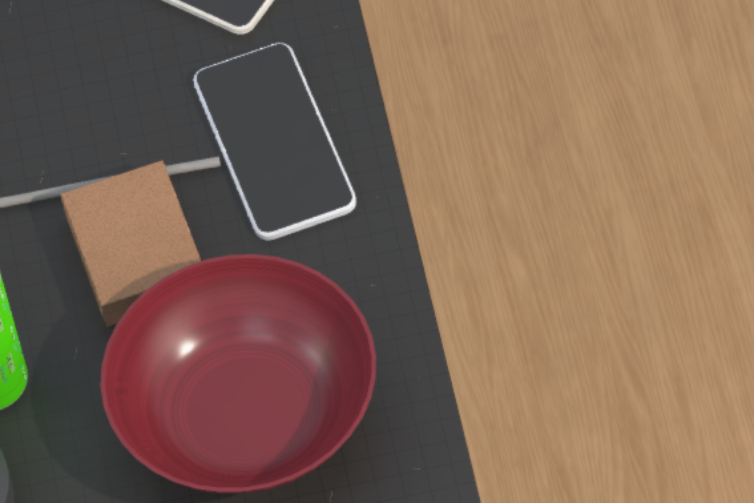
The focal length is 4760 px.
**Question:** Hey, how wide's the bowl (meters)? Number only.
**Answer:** 0.19

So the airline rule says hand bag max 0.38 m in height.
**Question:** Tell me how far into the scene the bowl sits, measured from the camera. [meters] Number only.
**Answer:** 3.25

